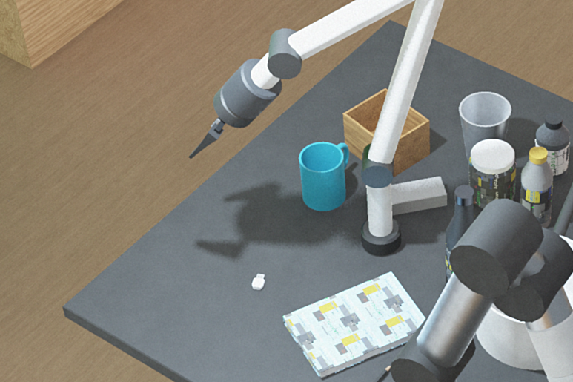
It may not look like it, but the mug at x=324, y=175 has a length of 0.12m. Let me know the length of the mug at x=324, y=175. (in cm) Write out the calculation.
Real span = 12.0 cm, as given
No estimate is needed, so the answer is 12.0 cm.
